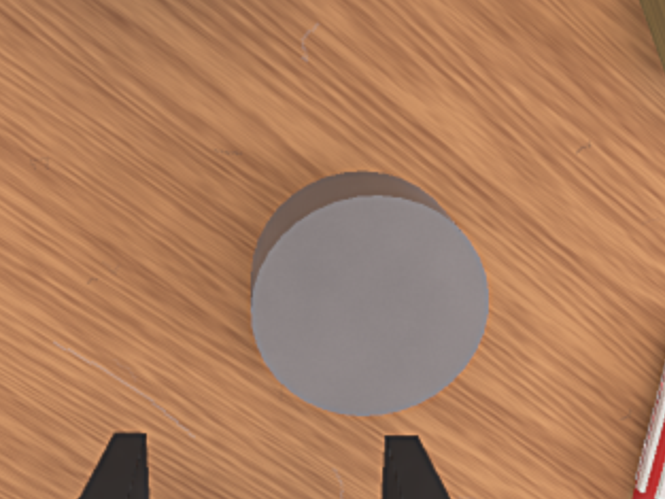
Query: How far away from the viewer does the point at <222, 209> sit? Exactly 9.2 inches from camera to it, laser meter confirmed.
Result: 9.2 inches.
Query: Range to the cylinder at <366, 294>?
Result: 8.5 inches.
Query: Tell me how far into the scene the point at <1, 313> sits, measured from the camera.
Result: 9.3 inches.
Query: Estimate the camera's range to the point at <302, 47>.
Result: 8.8 inches.
